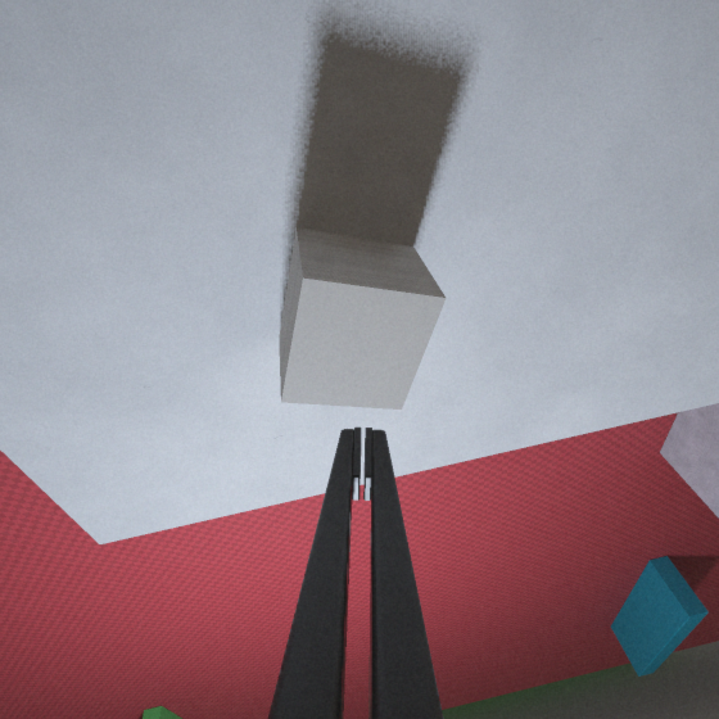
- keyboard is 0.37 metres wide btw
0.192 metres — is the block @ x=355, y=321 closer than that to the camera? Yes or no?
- Yes
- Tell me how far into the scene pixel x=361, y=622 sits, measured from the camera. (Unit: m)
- About 2.054 metres
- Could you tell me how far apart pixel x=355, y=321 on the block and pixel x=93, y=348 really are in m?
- About 0.133 metres
